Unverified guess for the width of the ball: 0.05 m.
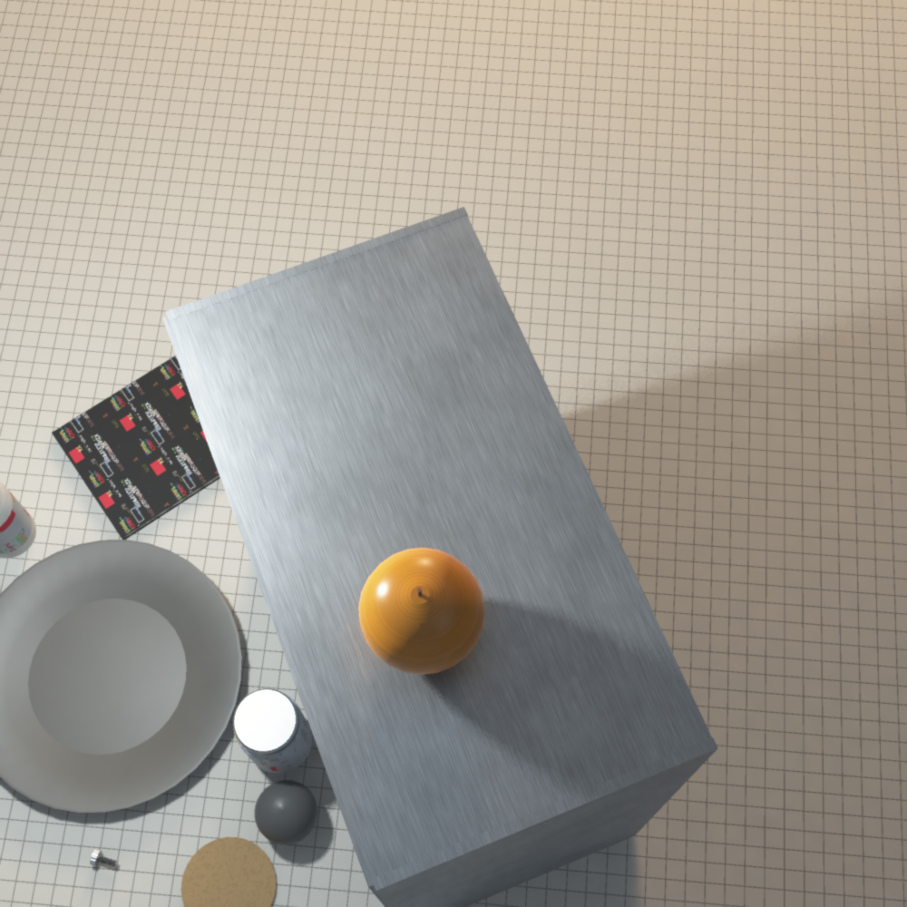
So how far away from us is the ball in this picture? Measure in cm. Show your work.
True span ≈ 5.5 cm
Endpoints: (254, 812), (316, 812)
Apparent span = 316 − 254 = 62 px
Focal length ≈ 1390 px
Distance = focal length × true span ÷ apparent span = 1390 × 5.5 ÷ 62 = 123.3 cm
